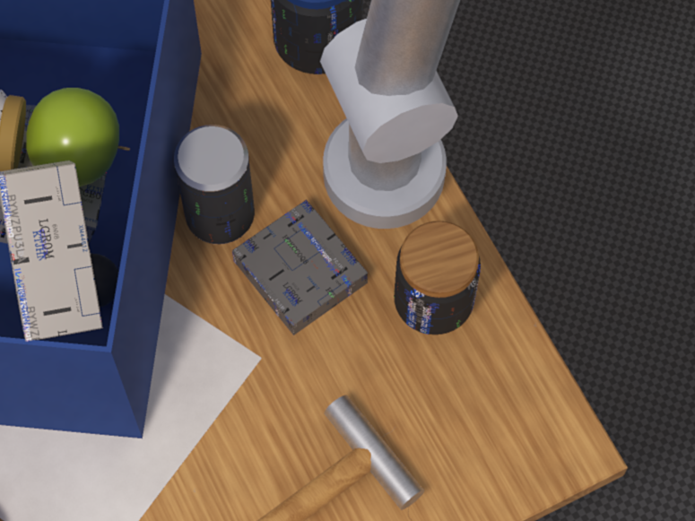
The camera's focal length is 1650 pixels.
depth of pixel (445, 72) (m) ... 2.4
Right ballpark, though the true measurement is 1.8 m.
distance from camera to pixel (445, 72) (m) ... 1.8
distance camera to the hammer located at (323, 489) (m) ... 1.1
